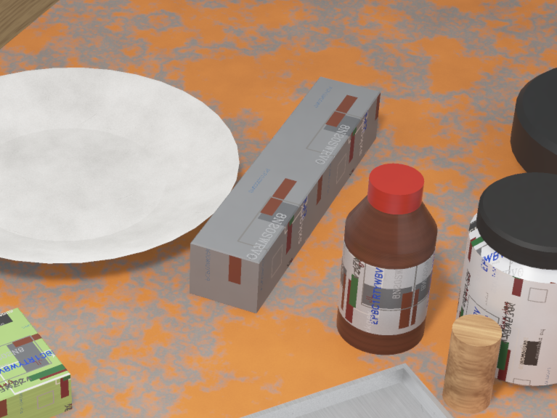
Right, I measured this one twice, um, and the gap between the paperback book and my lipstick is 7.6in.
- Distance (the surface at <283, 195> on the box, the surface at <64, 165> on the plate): 6.4in
